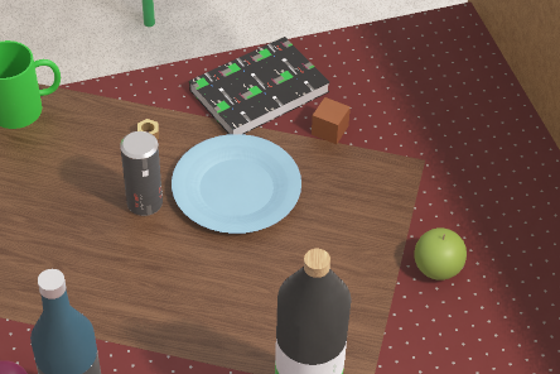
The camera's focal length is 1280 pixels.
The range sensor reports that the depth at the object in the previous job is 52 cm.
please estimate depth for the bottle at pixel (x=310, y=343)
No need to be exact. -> The camera is 153 cm from the bottle at pixel (x=310, y=343).
